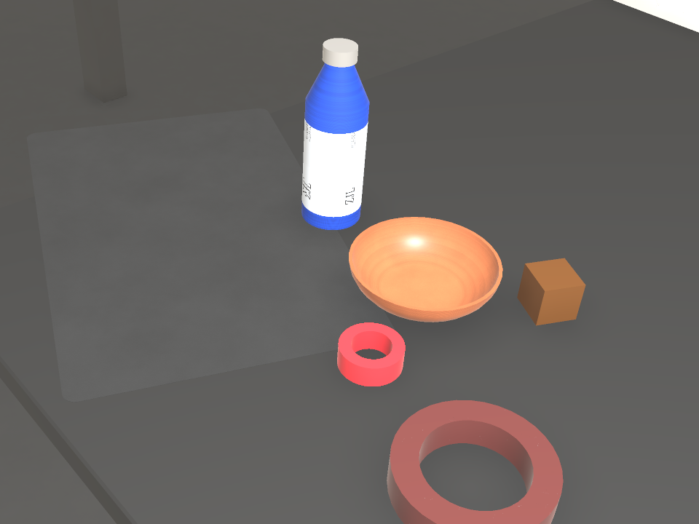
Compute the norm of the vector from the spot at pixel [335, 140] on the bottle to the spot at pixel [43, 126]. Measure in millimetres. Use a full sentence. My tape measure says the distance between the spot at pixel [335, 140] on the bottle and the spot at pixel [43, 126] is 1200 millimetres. The distance from the spot at pixel [335, 140] on the bottle to the spot at pixel [43, 126] is 1200 millimetres.
